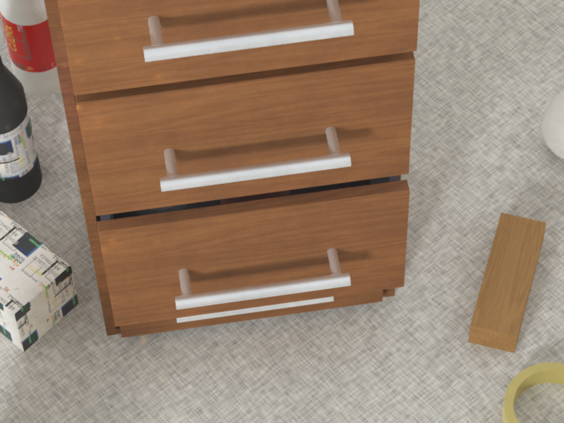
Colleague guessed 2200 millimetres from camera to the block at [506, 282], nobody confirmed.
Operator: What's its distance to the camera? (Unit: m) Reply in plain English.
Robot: Maybe 1.82 meters.
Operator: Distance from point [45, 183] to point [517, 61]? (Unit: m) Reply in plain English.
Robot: They're about 0.51 meters apart.
